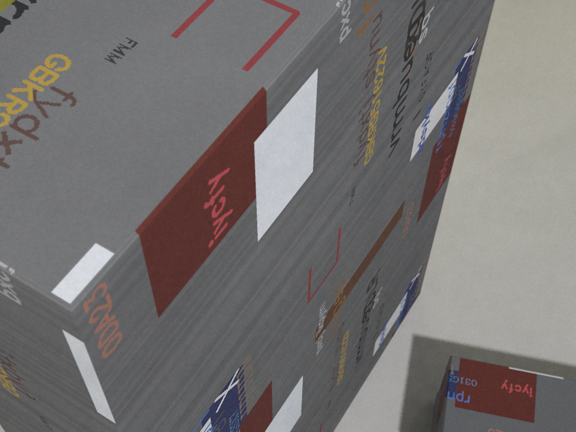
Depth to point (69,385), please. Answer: About 17.3 cm.
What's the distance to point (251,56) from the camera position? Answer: About 17 cm.
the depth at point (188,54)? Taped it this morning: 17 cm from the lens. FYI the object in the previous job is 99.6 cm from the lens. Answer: 17 cm.
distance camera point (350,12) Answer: About 18.6 cm.
